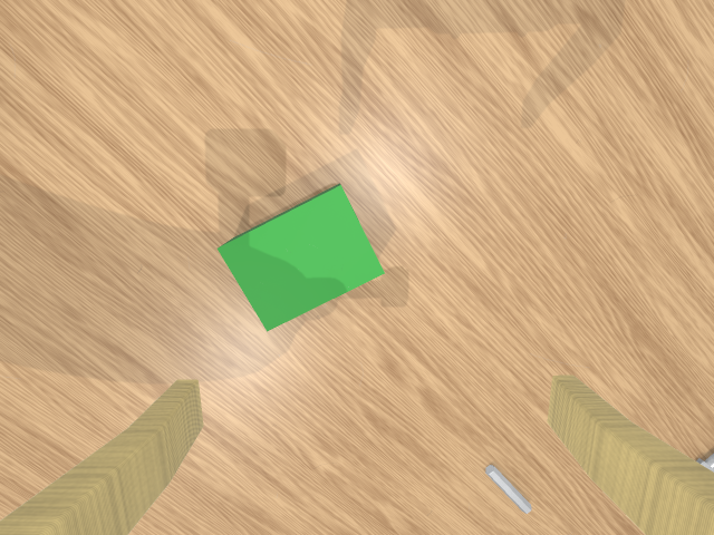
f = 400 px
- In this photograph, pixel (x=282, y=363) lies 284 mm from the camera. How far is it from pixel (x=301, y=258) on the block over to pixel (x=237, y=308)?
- around 75 mm
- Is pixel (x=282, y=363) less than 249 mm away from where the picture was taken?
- no
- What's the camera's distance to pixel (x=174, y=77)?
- around 237 mm
